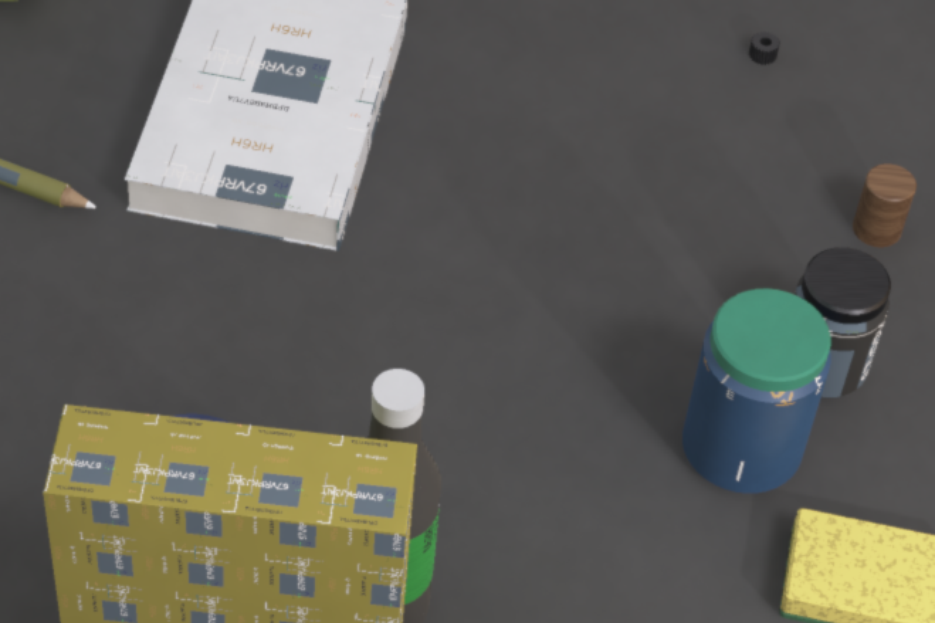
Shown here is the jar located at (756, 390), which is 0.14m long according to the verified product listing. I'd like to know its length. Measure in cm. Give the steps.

Real span ≈ 14.0 cm, as given
So the length is 14.0 cm.
